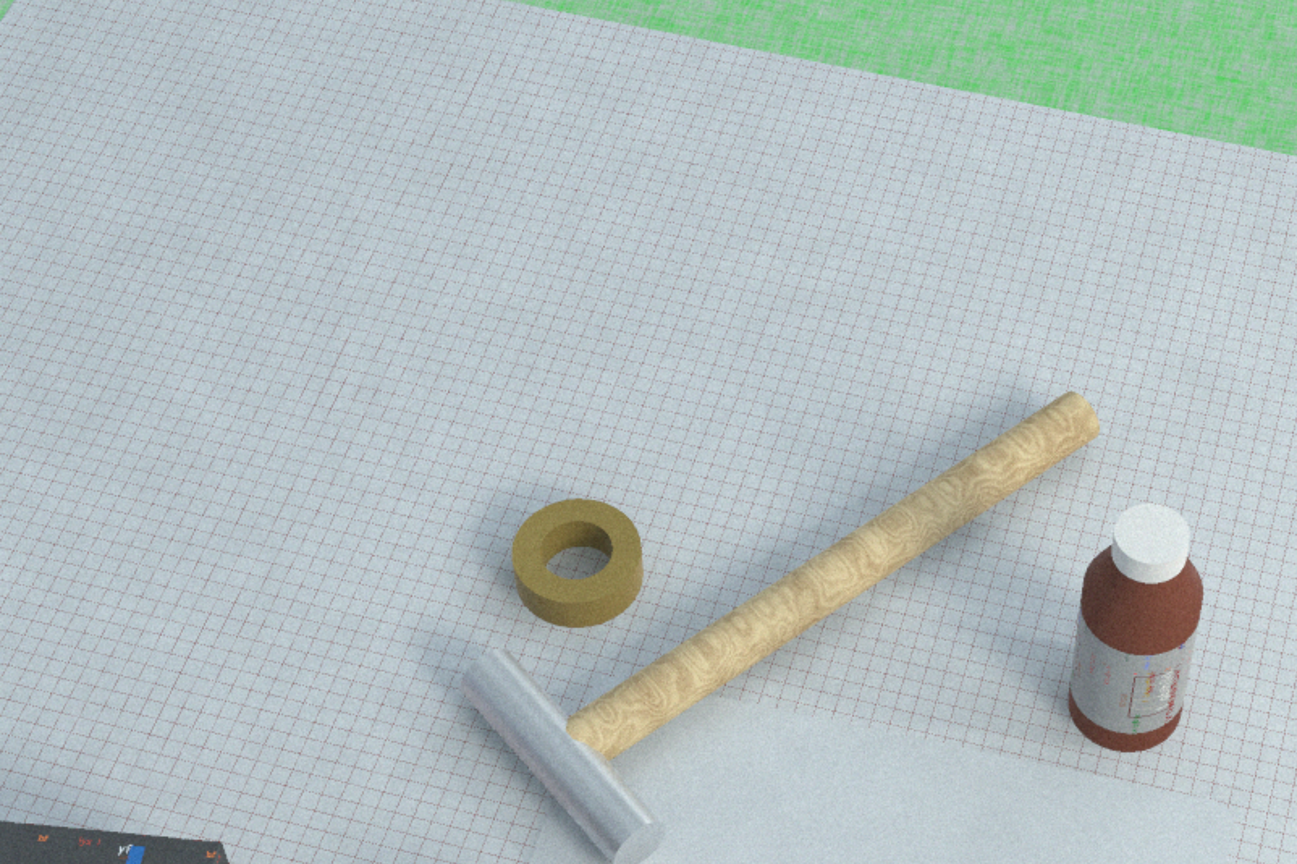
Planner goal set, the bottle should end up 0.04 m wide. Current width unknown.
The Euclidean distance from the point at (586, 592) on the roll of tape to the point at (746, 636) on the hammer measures 0.076 m.
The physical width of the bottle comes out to 0.048 m.
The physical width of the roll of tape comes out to 0.055 m.
